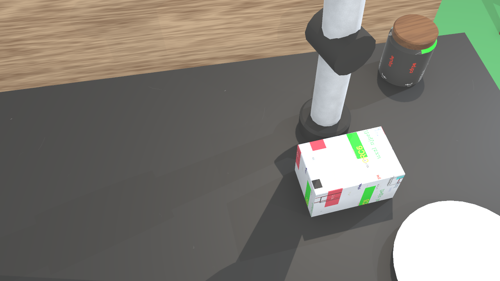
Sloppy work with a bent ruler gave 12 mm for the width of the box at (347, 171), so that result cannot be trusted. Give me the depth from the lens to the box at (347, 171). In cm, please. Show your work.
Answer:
Real size ≈ 13.7 cm
Edges: (299, 182), (397, 158)
Size in the image = √((397 − 299)² + (182 − 158)²) = 101 px
Focal length ≈ 440 px
Distance = focal length × real size / size in the image = 440 × 13.7 / 101 = 59.7 cm
